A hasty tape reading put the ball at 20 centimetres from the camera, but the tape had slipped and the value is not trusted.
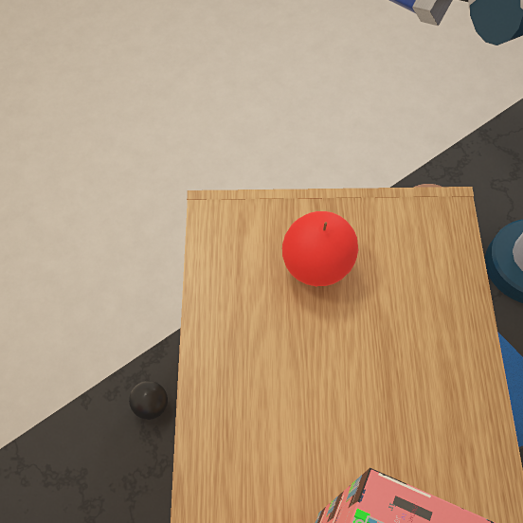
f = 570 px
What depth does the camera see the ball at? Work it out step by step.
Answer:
Real span ≈ 5.3 cm
Edges: (135, 386), (161, 412)
Apparent span = √((161 - 135)² + (412 - 386)²) = 37 px
Distance = focal length · real span / apparent span = 570 · 5.3 / 37 = 81.6 cm
